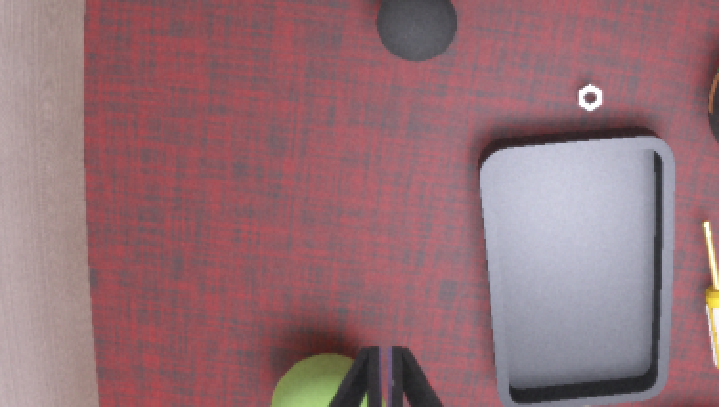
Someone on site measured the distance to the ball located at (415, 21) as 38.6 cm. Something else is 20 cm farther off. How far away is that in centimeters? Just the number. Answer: 58.6
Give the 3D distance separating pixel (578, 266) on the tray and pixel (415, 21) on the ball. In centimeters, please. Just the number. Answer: 18.7
